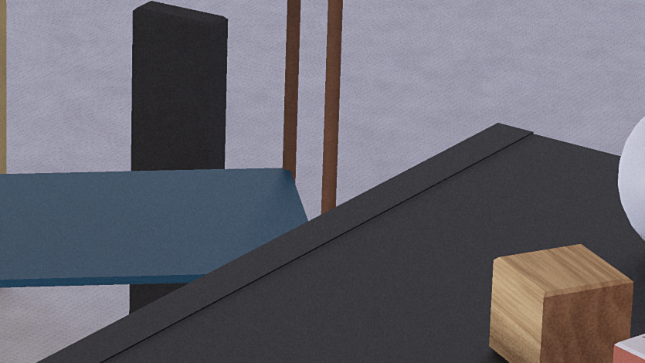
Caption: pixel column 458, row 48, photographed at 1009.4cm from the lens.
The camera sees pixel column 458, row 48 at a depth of 1009.4cm.
